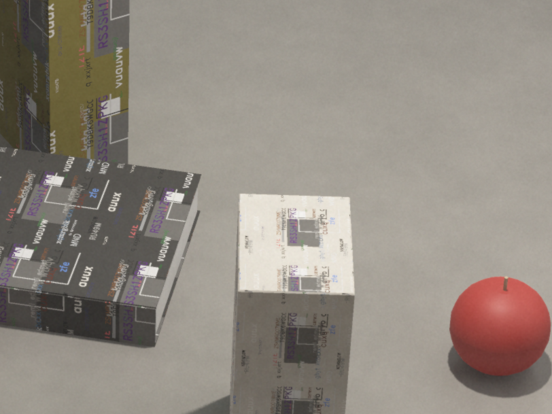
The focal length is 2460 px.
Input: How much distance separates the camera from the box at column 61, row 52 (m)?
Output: 1.7m
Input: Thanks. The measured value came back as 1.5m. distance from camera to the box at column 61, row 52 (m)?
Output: 1.5m
